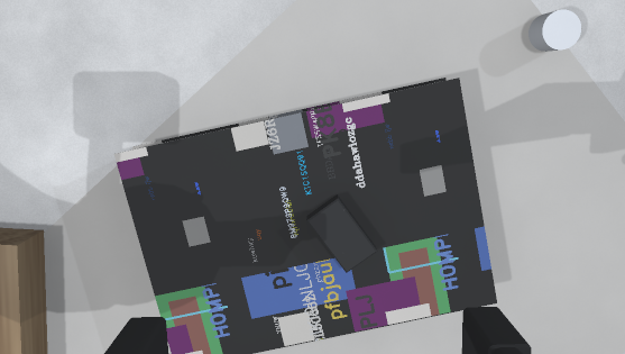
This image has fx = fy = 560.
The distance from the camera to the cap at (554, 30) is 28 centimeters.
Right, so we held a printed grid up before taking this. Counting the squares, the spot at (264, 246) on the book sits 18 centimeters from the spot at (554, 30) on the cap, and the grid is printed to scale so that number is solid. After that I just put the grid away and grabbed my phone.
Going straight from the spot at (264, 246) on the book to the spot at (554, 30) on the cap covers 18 centimeters.
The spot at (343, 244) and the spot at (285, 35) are 11 centimeters apart.
